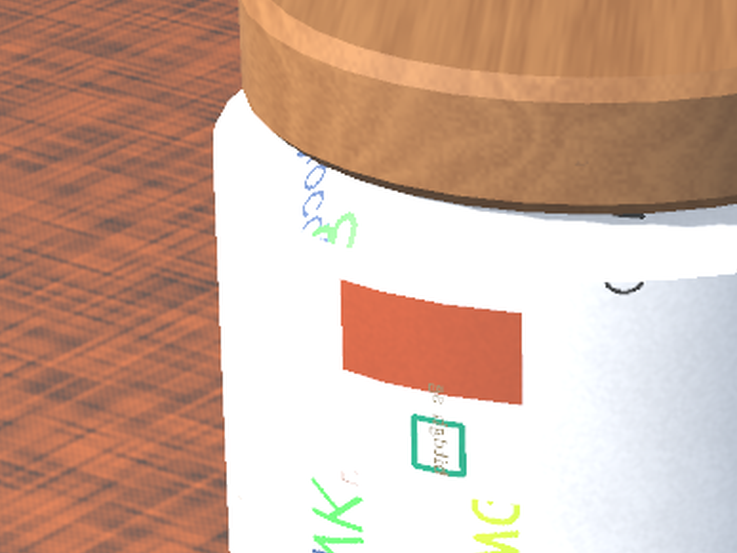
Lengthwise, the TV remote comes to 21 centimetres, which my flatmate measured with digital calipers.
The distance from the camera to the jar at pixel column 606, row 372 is 48 centimetres.
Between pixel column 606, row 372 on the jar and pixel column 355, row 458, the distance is 3 centimetres.
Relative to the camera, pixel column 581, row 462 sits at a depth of 48 centimetres.
